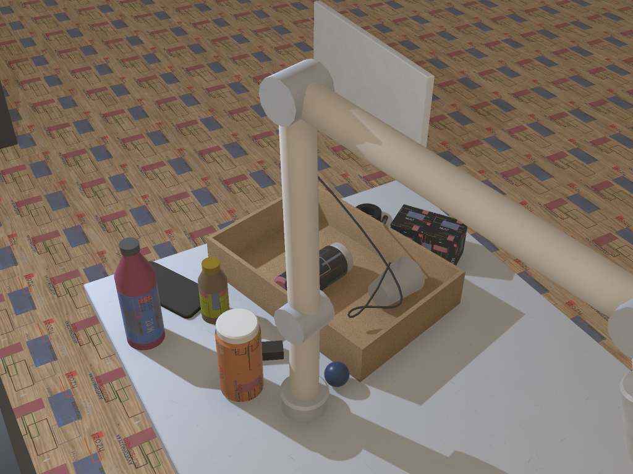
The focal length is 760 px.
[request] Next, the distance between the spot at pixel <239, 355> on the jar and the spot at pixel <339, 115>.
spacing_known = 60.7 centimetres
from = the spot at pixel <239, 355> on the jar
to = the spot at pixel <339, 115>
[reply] The direct distance between the spot at pixel <239, 355> on the jar and the spot at pixel <339, 115> works out to 60.7 centimetres.
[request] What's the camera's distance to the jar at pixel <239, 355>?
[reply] Measured from the camera, the jar at pixel <239, 355> is 150.1 centimetres away.
